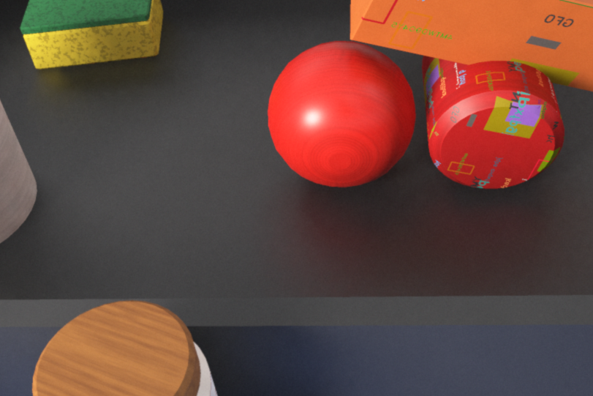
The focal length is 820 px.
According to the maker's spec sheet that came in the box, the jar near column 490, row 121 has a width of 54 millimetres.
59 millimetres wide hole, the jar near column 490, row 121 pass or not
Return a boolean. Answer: true
